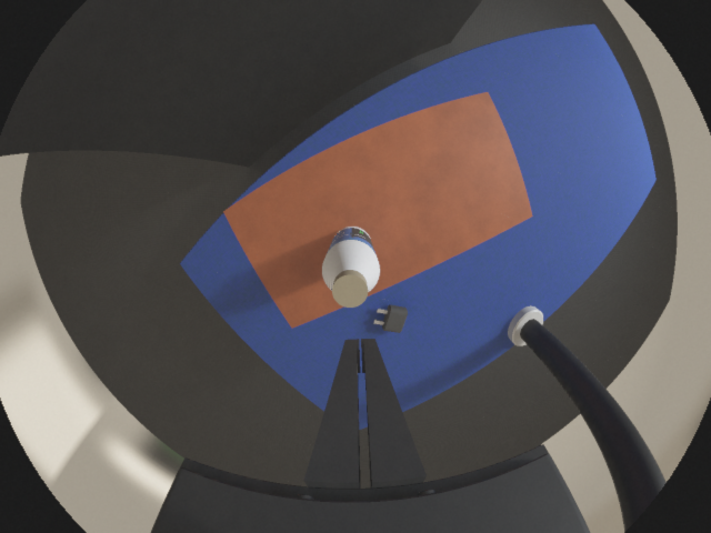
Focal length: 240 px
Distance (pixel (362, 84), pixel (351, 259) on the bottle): 1.147 m
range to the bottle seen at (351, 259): 0.218 m
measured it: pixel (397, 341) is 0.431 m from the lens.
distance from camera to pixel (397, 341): 0.431 m
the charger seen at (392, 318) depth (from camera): 0.389 m
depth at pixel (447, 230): 0.365 m
